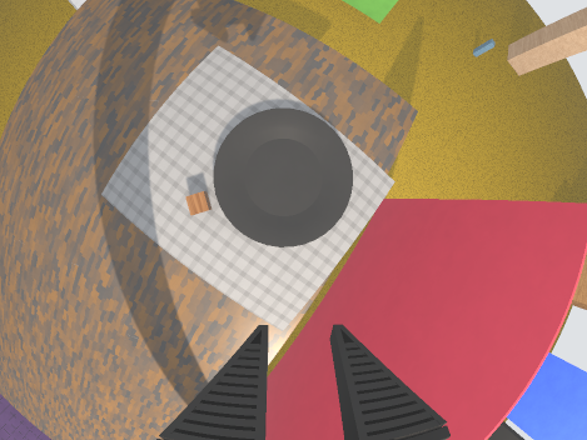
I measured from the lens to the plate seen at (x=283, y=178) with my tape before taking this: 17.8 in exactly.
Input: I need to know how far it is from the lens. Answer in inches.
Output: The z-distance from the camera to the plate seen at (x=283, y=178) is 17.8 in.
